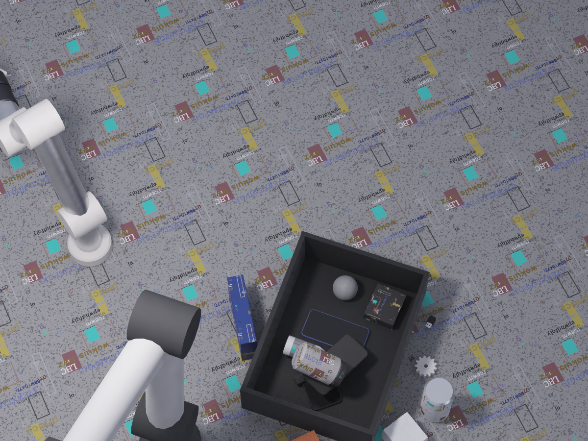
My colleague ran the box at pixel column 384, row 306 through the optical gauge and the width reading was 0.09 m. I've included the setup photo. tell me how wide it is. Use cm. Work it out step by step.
True size = 9.0 cm, as given
There's nothing to calculate: the width is 9.0 cm.
